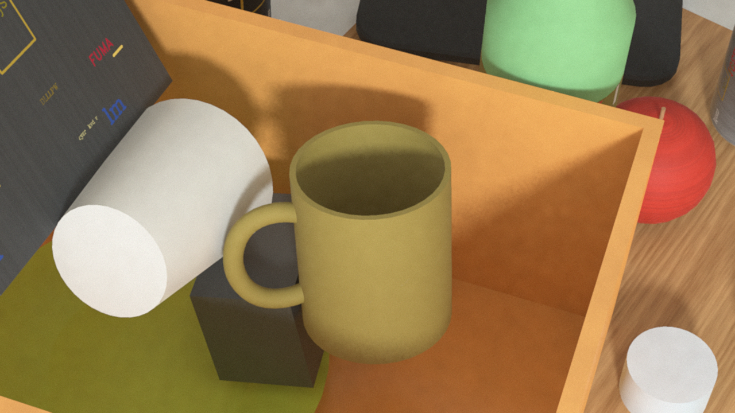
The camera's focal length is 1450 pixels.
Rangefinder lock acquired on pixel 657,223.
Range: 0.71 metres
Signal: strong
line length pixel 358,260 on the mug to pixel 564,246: 0.14 metres.
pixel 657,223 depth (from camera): 0.71 metres.
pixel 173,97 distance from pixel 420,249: 0.17 metres.
